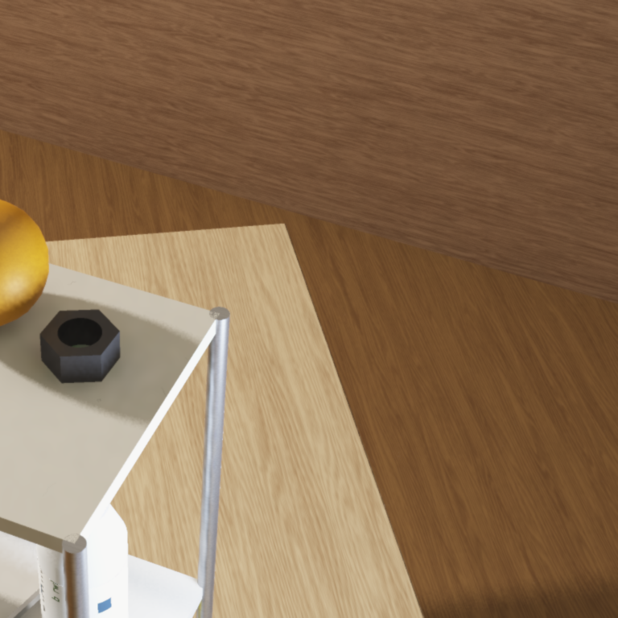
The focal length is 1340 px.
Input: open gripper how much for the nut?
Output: Approx. 3.6 centimetres.
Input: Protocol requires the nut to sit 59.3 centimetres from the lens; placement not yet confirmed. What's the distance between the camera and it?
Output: Approx. 63.2 centimetres.
